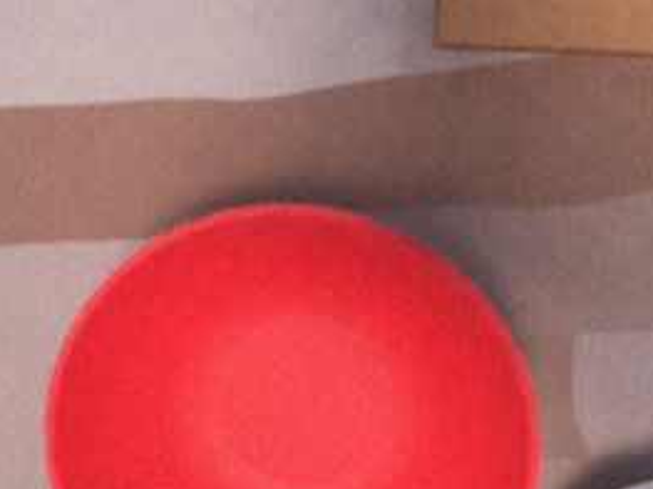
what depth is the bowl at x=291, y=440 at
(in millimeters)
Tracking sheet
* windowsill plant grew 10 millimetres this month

328 millimetres.

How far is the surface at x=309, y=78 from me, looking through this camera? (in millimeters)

308 millimetres.

